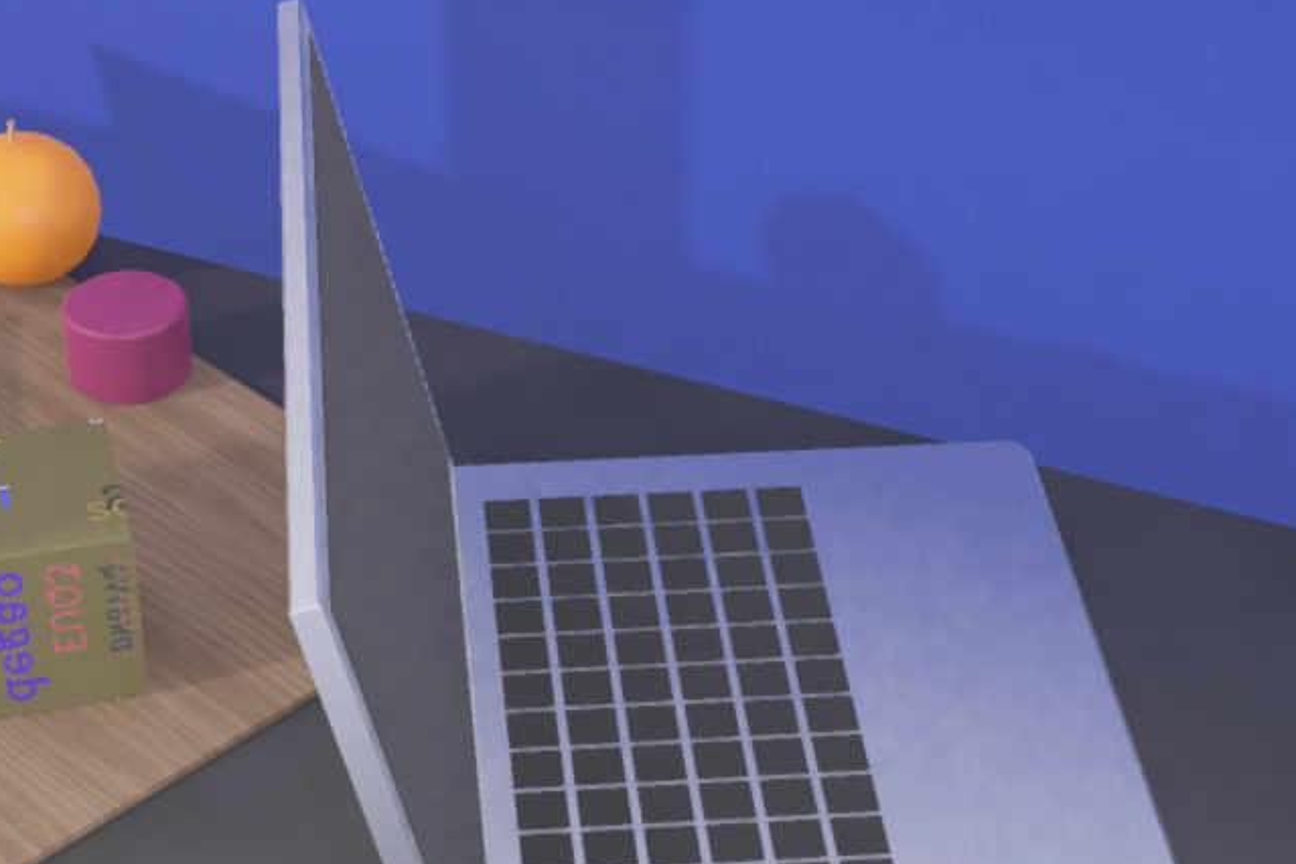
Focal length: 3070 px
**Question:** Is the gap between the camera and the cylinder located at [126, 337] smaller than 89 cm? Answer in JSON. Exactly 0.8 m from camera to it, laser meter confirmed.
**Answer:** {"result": true}

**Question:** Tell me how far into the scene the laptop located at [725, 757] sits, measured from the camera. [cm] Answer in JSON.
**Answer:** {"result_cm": 68.8}

